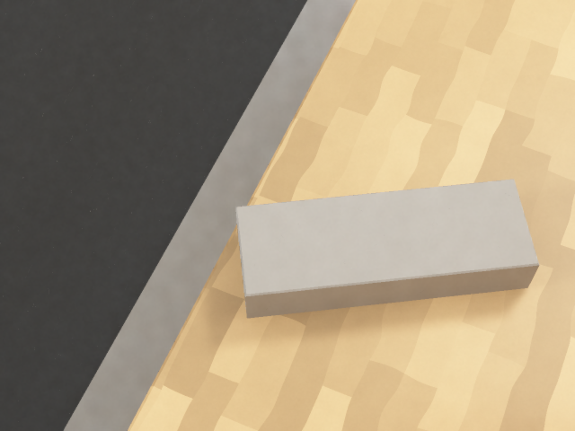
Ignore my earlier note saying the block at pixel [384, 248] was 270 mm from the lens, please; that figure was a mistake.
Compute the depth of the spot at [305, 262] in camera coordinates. 522 mm
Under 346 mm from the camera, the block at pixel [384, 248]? Nope
